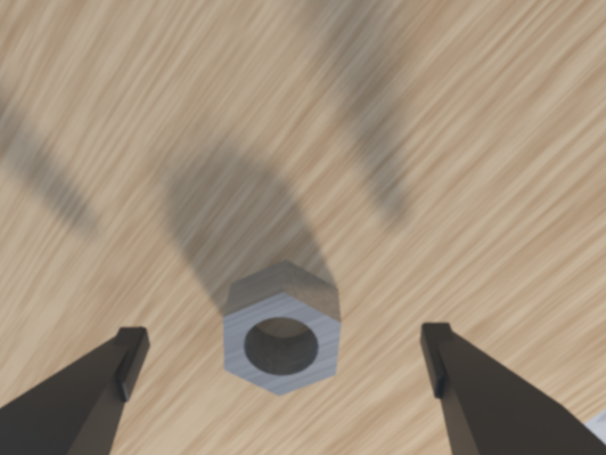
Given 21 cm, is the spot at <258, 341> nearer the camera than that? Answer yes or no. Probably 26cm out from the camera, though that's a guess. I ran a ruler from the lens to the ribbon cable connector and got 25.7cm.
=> Yes
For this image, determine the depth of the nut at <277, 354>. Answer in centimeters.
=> 15.9 cm
